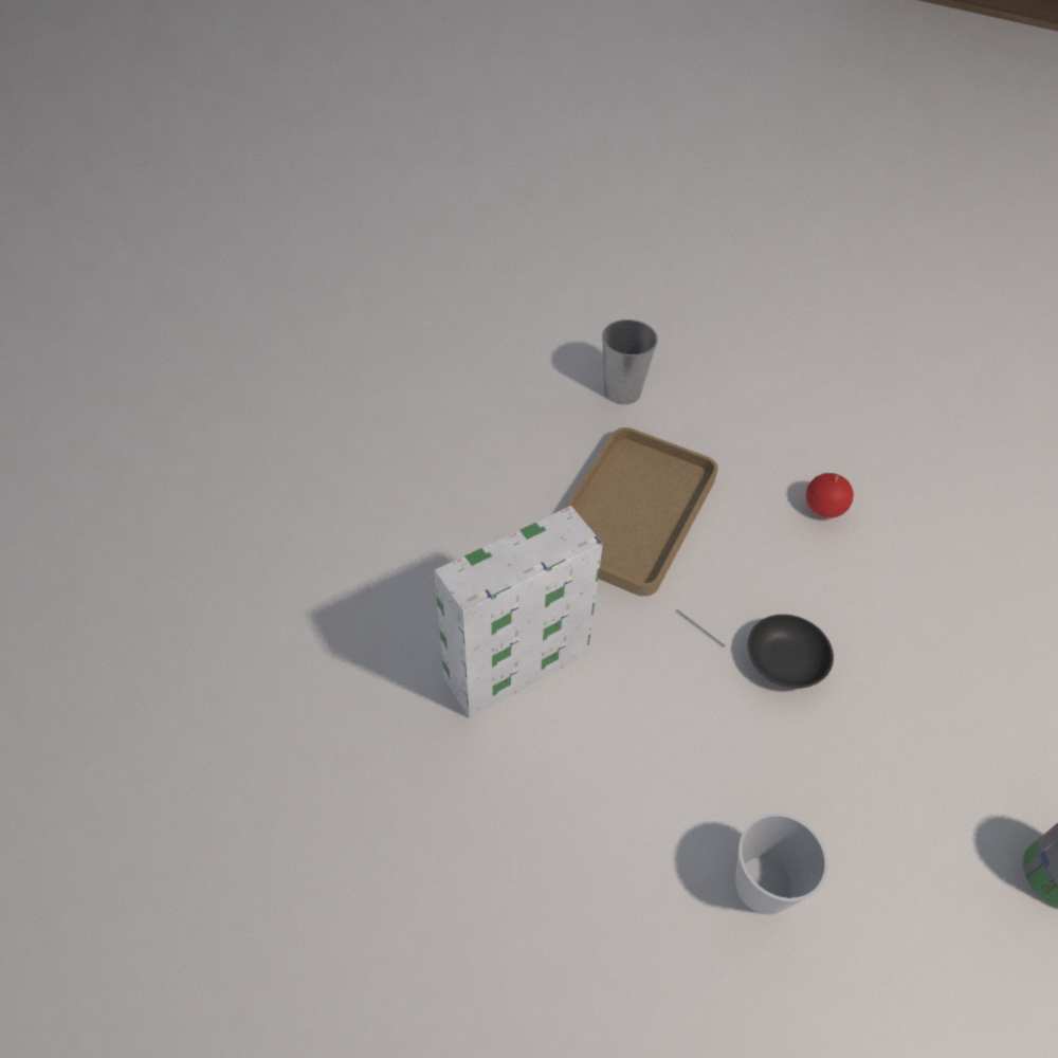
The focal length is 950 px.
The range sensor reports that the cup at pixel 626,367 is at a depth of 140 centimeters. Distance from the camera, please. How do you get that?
Distance from the camera = 140.0 cm (from the question)
No estimate is needed, so the answer is 140.0 cm.
